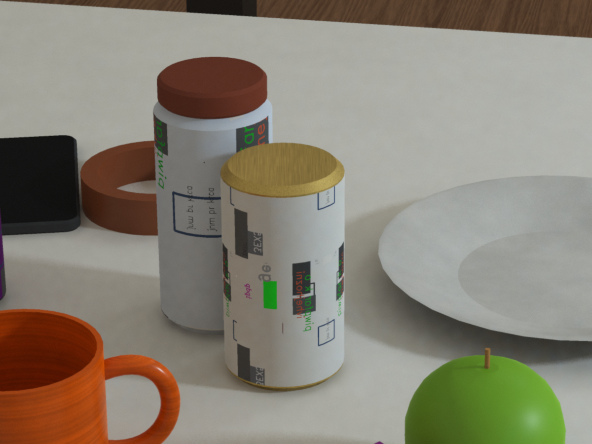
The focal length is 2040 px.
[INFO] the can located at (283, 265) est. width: 7 cm
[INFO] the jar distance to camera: 112 cm
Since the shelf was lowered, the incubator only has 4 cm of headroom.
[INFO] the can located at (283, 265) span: 13 cm
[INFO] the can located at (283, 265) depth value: 107 cm
